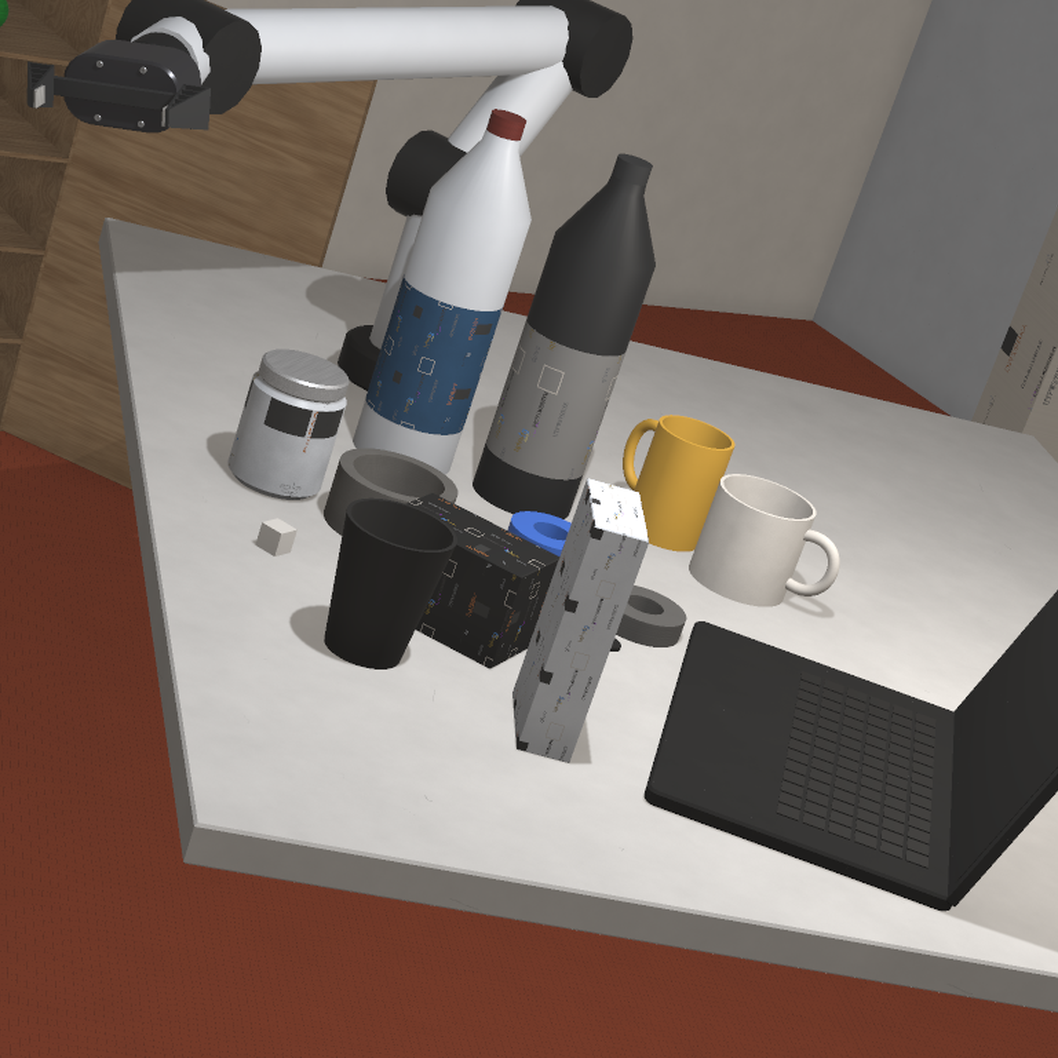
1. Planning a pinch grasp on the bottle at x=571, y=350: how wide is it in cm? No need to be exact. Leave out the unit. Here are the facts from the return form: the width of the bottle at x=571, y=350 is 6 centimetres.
6
